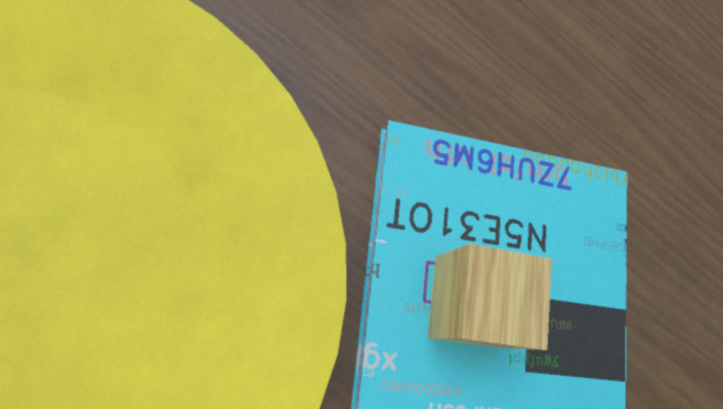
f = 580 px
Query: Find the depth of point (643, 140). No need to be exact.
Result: 32 cm
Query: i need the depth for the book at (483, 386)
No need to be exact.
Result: 25 cm
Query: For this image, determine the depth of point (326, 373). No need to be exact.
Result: 23 cm
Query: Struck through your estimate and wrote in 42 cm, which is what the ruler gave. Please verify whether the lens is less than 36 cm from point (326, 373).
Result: no
